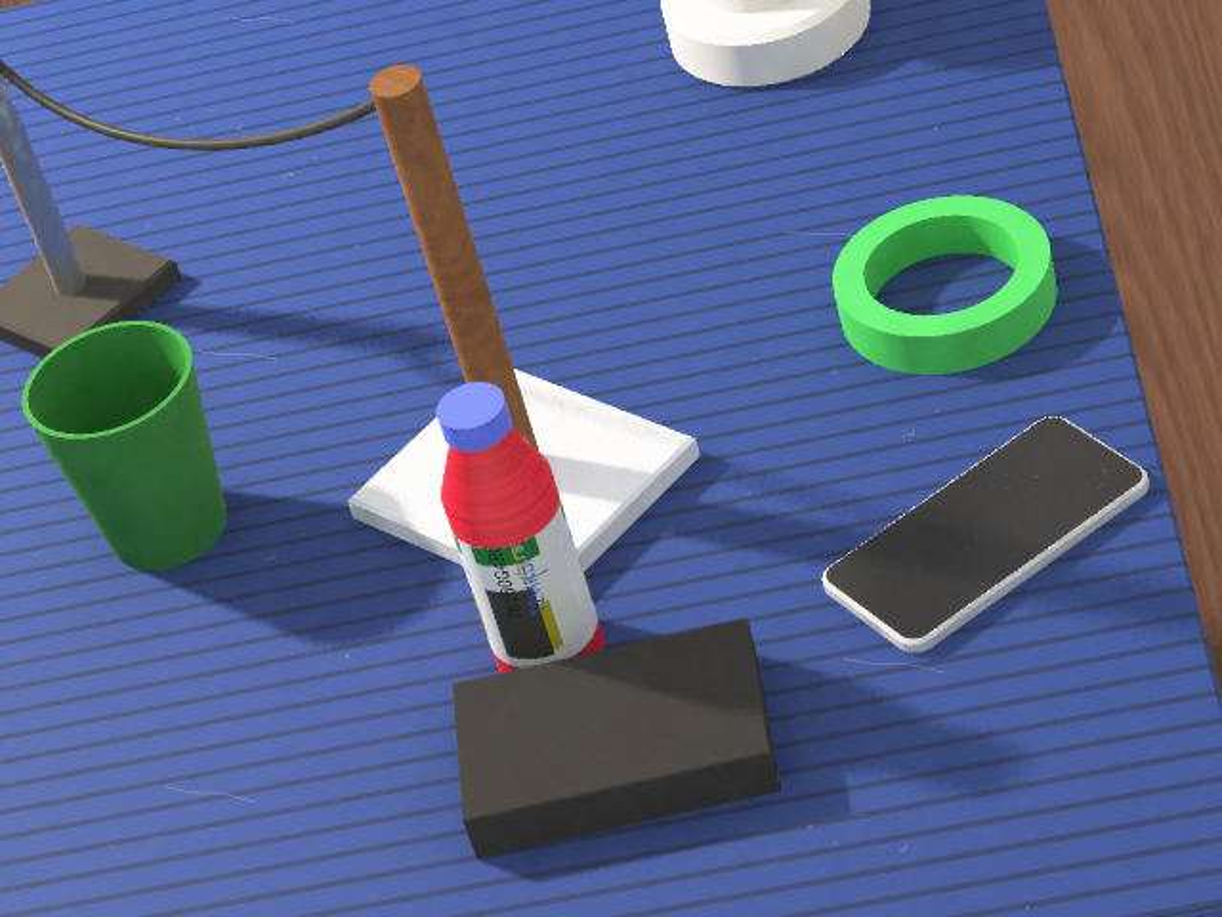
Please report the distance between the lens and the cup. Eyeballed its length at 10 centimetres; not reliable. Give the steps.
Physical size ~ 11.8 cm
Edges: (78, 336), (212, 543)
Apparent size = sqrt((212 - 78)**2 + (543 - 336)**2) = 247 px
Focal length ~ 3400 px
Distance = focal length * physical size / apparent size = 3400 * 11.8 / 247 = 162.4 cm
